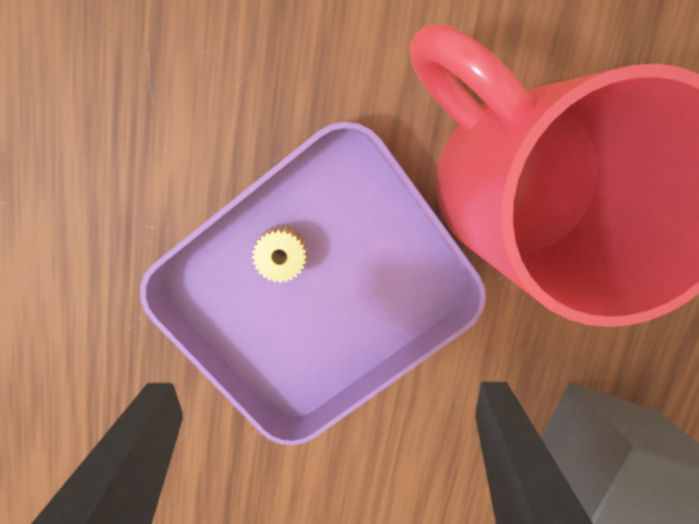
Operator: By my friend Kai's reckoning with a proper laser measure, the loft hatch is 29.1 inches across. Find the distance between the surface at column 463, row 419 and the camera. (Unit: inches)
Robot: 9 inches.
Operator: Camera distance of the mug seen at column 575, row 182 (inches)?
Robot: 7.7 inches.
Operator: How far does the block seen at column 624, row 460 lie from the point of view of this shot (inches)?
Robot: 7.1 inches.
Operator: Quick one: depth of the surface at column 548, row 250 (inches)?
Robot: 7.8 inches.
